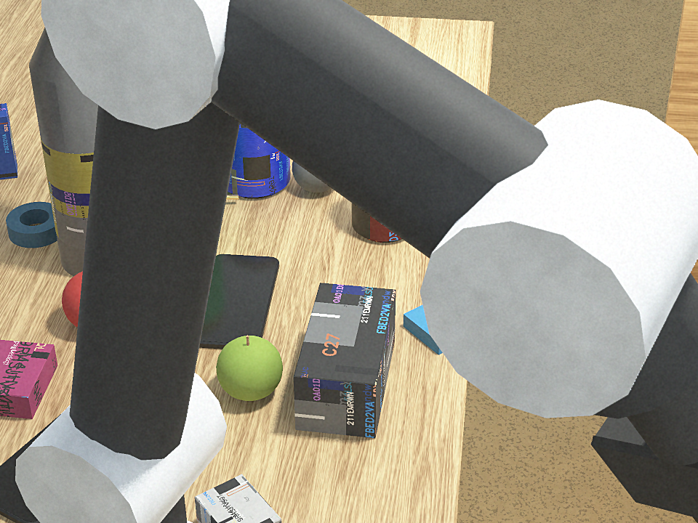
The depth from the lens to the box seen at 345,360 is 1.21 metres.
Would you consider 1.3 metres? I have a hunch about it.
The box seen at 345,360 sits 1.21 metres from the camera.
